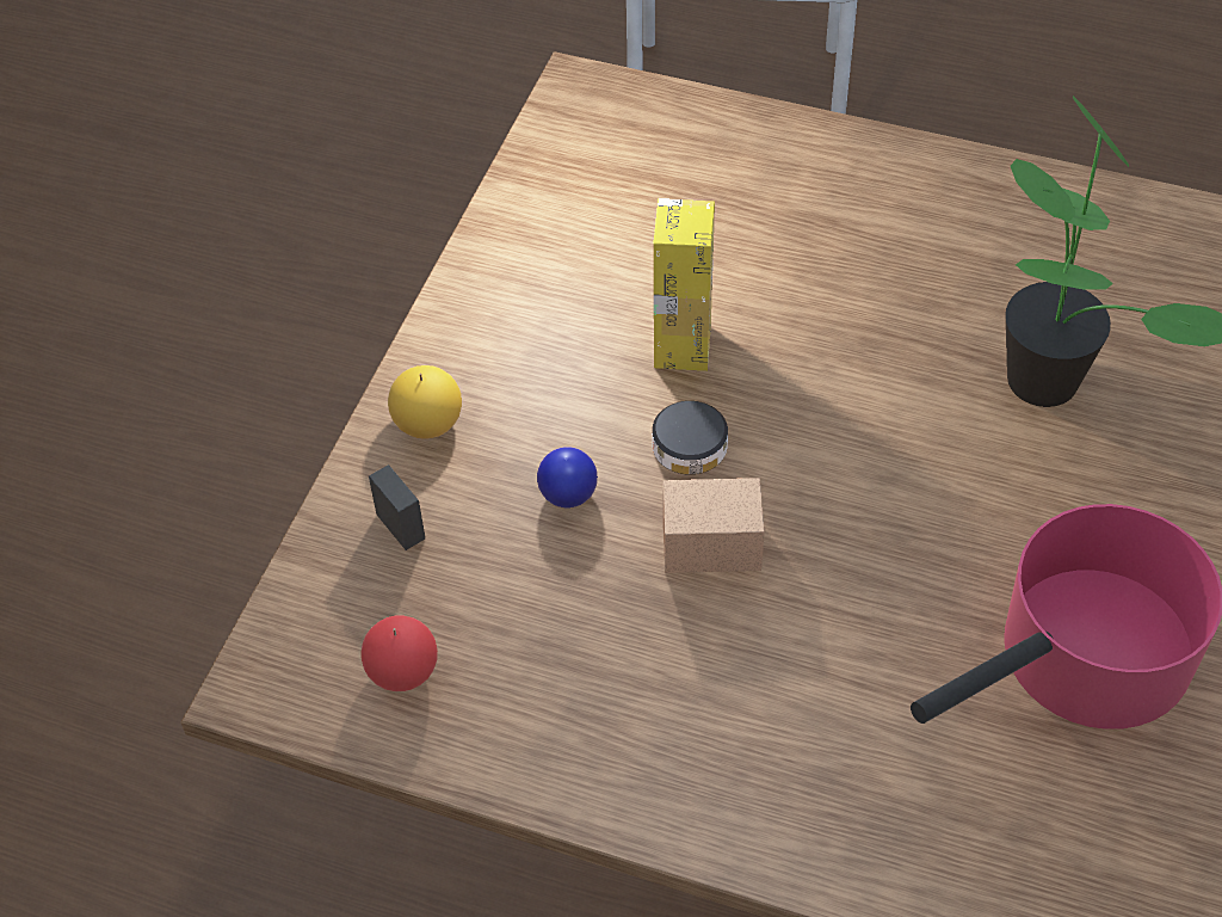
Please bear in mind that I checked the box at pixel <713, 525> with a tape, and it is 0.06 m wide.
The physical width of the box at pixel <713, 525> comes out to 0.06 m.
